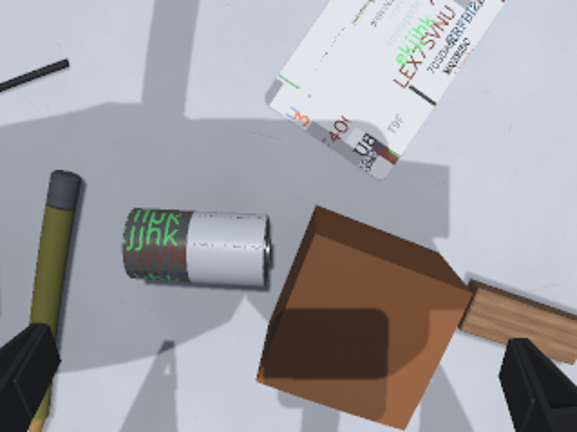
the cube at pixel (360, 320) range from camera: 169 mm
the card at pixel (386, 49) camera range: 203 mm
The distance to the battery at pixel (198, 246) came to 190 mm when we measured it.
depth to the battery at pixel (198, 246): 190 mm
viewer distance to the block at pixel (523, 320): 201 mm
